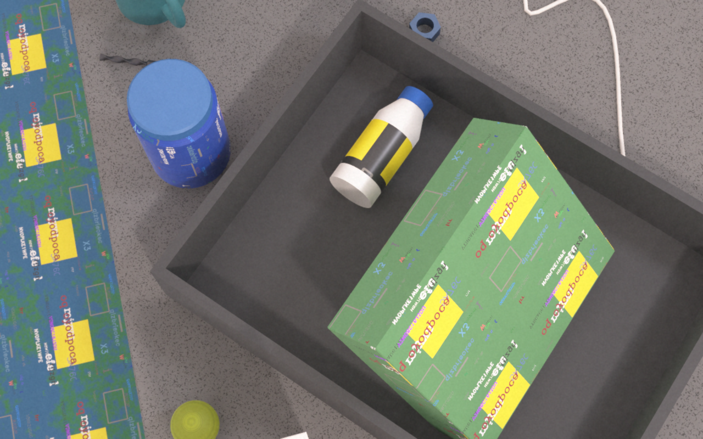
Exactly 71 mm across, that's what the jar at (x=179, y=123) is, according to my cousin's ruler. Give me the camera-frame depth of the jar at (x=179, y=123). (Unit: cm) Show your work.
Actual size = 7.1 cm (given)
Opposite edges: (140, 142), (218, 103)
Apparent size = √((218 − 140)² + (142 − 103)²) = 87 px
Focal length ≈ 1060 px
Distance from the camera = focal length × actual size ÷ apparent size = 1060 × 7.1 ÷ 87 = 86.5 cm
